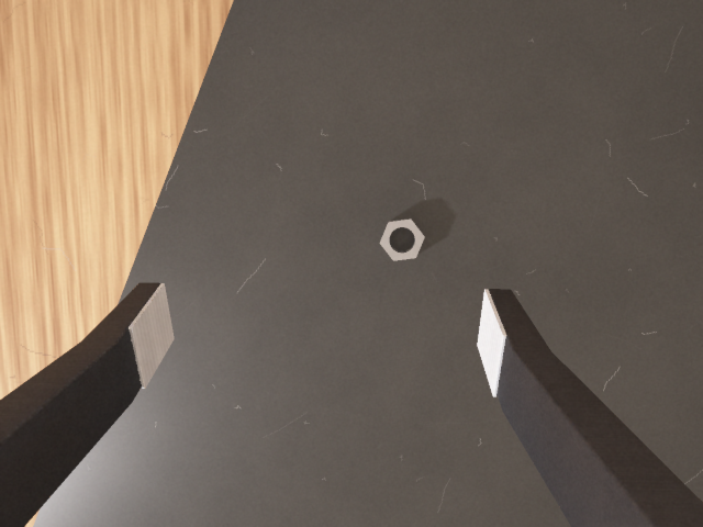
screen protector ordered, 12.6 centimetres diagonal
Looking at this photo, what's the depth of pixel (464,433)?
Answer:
The camera is 23 centimetres from pixel (464,433).
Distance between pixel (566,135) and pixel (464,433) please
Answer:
That's roughly 13.2 centimetres.
